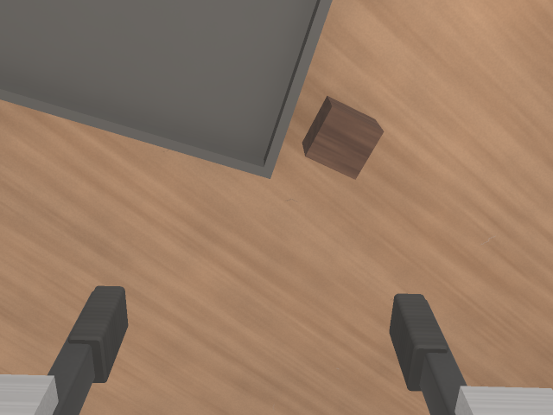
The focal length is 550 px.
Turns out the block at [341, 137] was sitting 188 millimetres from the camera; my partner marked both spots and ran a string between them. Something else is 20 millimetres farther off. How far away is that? 208 millimetres
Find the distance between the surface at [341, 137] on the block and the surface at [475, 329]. 115 millimetres
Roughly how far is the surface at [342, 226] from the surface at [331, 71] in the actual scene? 61 millimetres
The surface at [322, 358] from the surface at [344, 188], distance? 83 millimetres
